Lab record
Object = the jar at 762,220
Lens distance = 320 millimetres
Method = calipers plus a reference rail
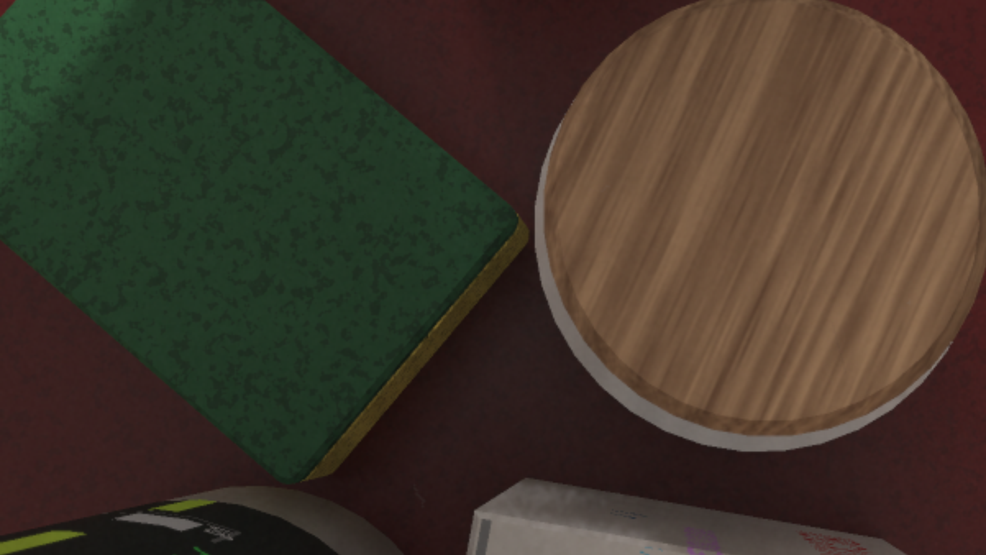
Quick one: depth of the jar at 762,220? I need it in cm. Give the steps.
Distance ≈ 32.0 cm (given)
Answer: 32.0 cm
